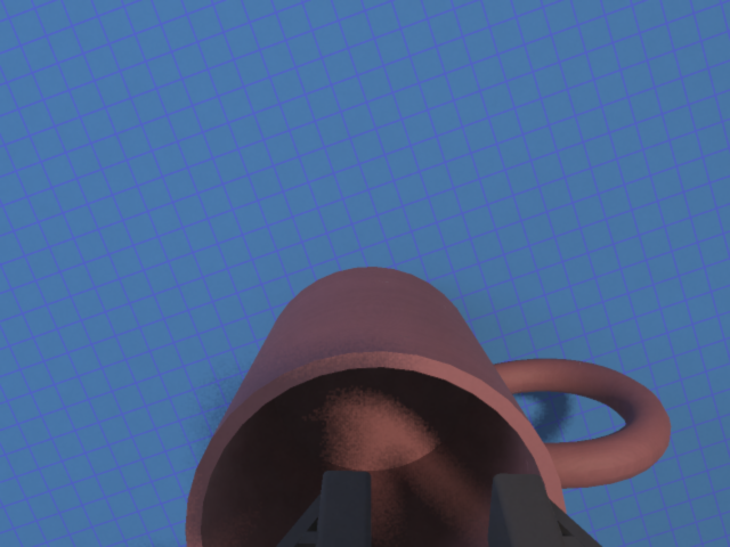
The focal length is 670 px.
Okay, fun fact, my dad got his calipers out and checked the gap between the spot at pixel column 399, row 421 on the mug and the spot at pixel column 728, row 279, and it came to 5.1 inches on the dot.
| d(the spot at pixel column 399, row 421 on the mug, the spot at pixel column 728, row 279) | 5.1 inches. |
